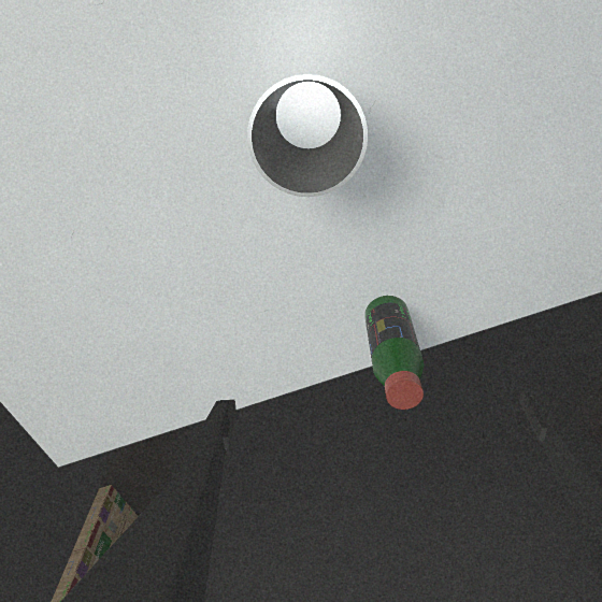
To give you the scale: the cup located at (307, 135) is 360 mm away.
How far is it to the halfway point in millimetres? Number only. 180
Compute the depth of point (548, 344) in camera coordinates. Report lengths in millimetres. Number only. 1143
